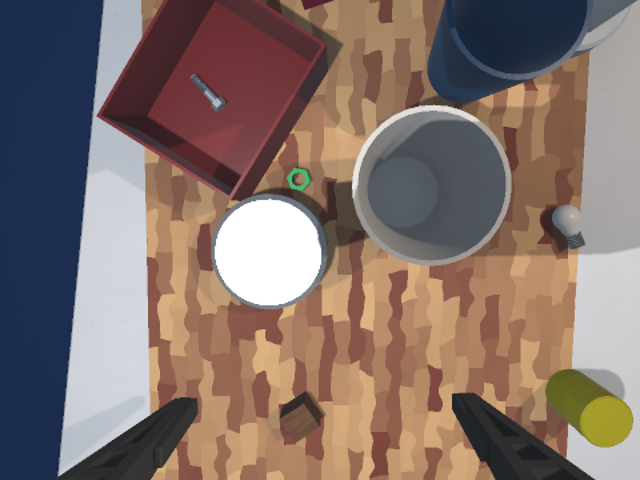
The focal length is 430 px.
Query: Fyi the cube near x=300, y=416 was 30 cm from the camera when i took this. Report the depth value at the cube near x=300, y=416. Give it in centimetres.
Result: 30 centimeters
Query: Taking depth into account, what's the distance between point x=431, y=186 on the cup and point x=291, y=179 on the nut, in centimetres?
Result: 9.8 centimeters
